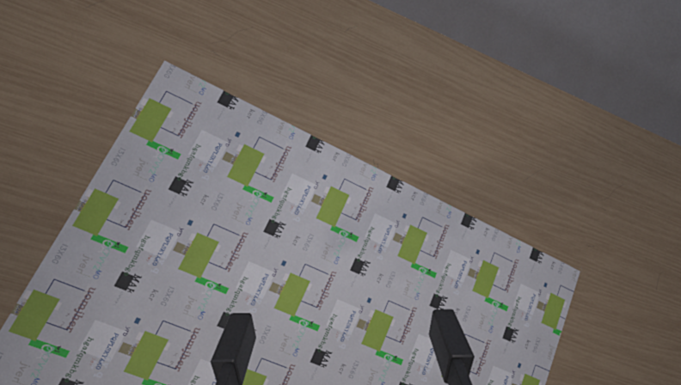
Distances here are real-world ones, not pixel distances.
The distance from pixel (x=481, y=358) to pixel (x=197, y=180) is 203 mm.
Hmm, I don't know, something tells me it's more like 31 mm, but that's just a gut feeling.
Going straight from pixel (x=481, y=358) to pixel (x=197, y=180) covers 203 mm.
